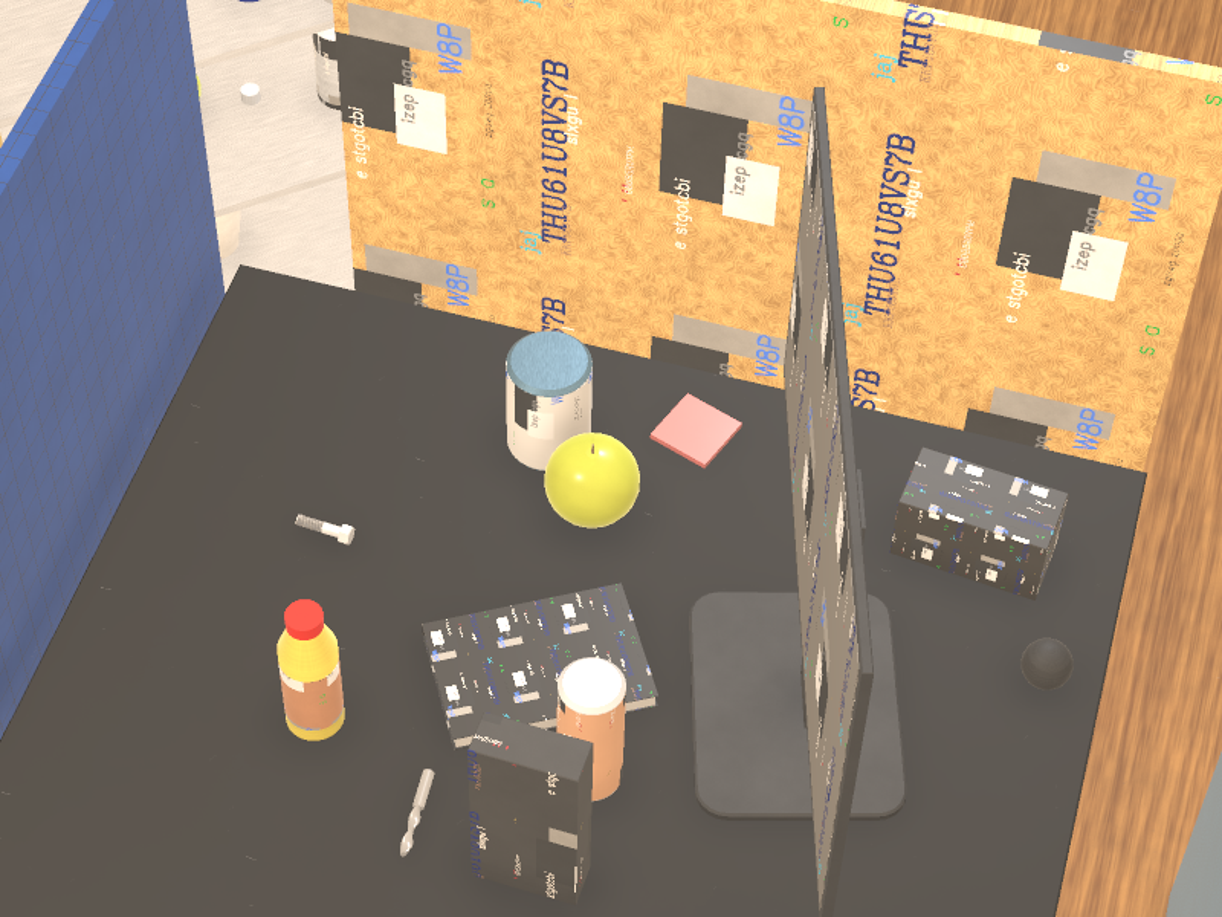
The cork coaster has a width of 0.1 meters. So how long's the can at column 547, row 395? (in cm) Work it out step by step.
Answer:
Depth ≈ 236.7 cm
Opposite edges: (549, 330), (549, 459)
Size in pixels = 459 − 330 = 129 px
Focal length ≈ 2740 px
Physical size = depth × size in pixels ÷ focal length = 236.7 × 129 ÷ 2740 = 11.1 cm
